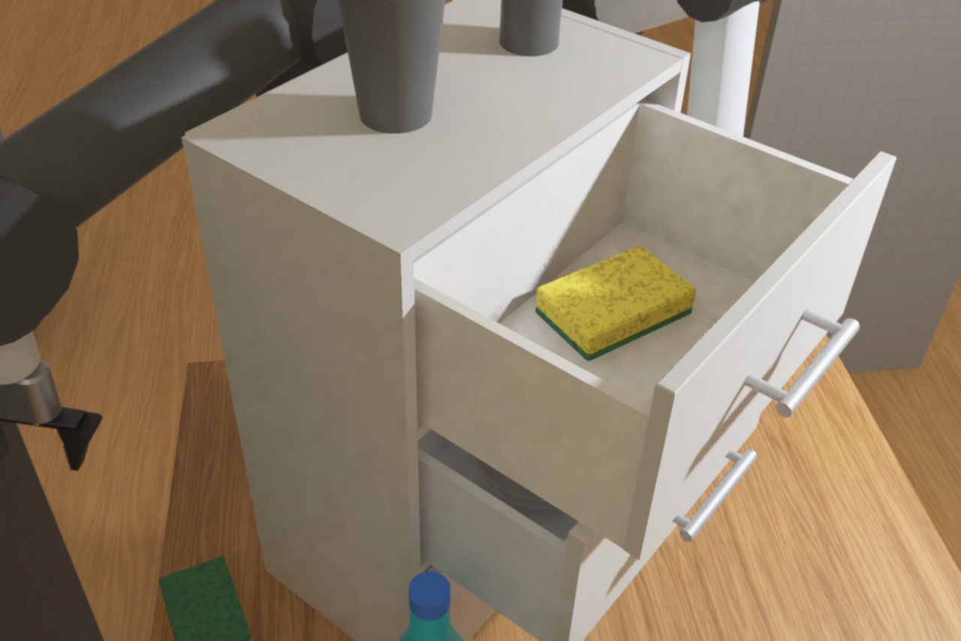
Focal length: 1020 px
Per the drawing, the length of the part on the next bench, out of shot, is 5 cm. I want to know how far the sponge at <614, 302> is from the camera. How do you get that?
Real size ≈ 10.9 cm
Edges: (553, 329), (675, 272)
Apparent size = √((675 - 553)² + (329 - 272)²) = 135 px
Distance from the camera = focal length · real size / apparent size = 1020 · 10.9 / 135 = 82.4 cm
